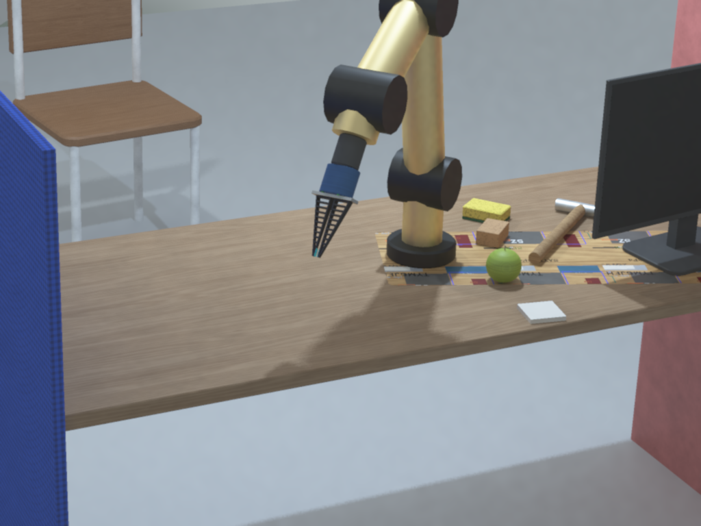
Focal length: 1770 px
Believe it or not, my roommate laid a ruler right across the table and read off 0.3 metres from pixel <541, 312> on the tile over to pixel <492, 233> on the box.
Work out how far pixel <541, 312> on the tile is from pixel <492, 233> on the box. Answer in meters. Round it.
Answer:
0.3 metres
